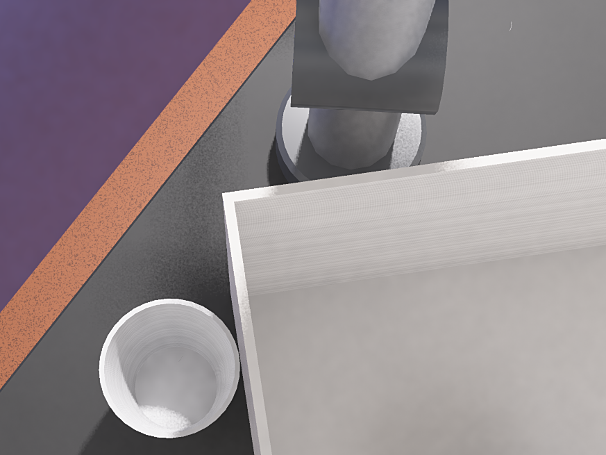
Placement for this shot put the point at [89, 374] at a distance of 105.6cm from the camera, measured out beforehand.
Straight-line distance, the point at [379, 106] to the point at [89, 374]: 32.1cm.
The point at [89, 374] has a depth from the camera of 105.6cm.
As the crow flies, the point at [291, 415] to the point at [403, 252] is 15.1cm.
